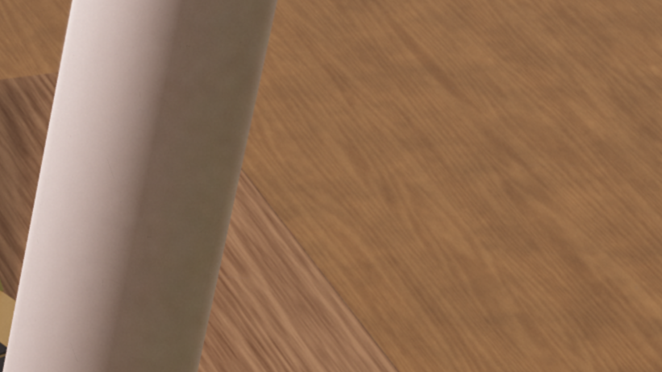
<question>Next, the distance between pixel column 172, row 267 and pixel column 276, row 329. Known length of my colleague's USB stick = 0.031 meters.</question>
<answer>0.67 meters</answer>
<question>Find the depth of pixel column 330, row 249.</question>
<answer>3.19 meters</answer>
